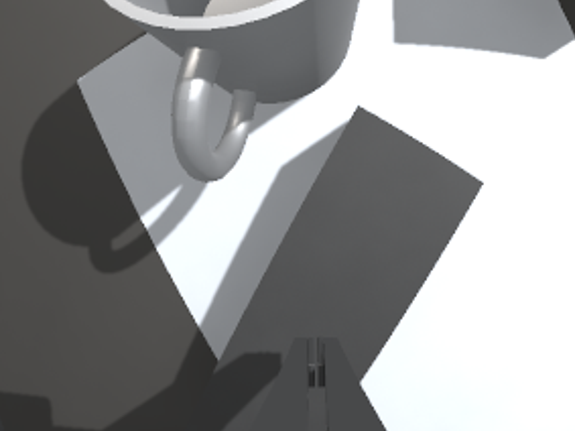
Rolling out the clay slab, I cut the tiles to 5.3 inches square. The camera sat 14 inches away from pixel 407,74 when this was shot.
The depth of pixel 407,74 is 14 inches.
